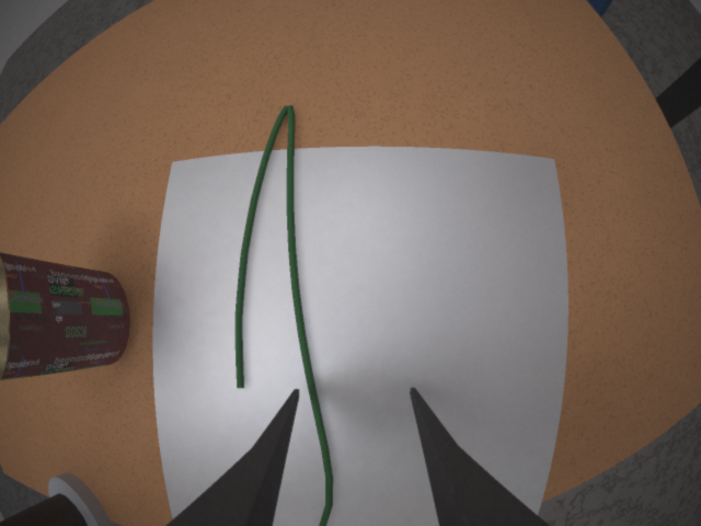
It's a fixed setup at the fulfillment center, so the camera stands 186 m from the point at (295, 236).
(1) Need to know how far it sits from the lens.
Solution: 186 m can't be right. It looks like about 186 millimetres.
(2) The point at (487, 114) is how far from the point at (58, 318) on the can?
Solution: ~299 millimetres.
